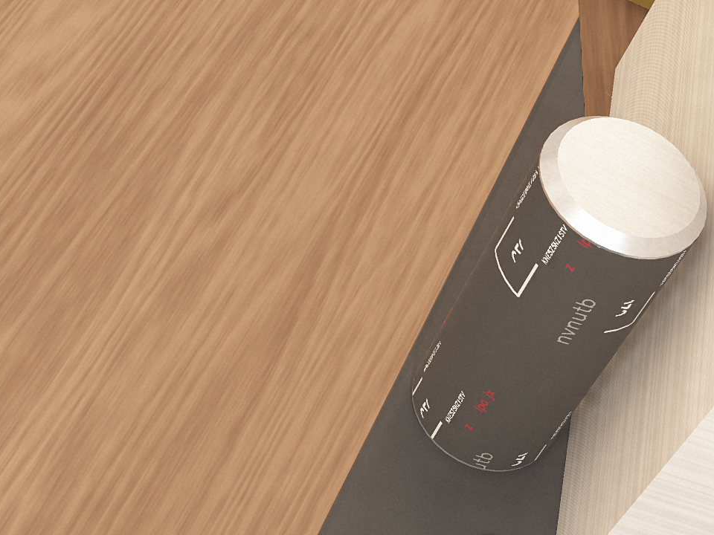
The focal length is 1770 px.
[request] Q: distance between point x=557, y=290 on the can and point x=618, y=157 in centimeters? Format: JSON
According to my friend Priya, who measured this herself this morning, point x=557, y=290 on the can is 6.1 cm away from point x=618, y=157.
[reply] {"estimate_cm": 6.1}
